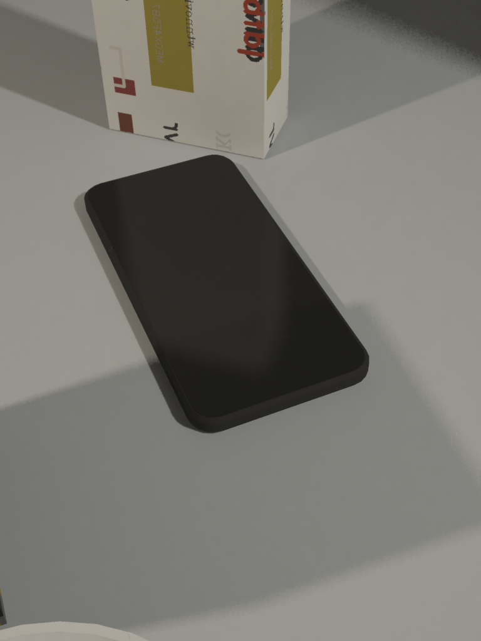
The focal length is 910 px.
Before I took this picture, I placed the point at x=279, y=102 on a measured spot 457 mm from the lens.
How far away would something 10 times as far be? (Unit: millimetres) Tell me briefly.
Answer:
That comes to 4570 mm.
